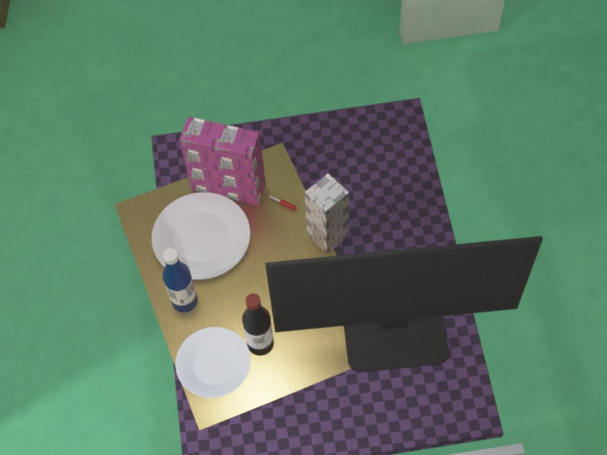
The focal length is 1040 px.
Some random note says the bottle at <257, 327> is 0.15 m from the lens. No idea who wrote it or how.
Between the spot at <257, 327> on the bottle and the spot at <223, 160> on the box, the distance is 0.4 m.
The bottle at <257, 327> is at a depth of 2.16 m.
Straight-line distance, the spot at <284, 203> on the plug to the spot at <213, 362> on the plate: 0.42 m.
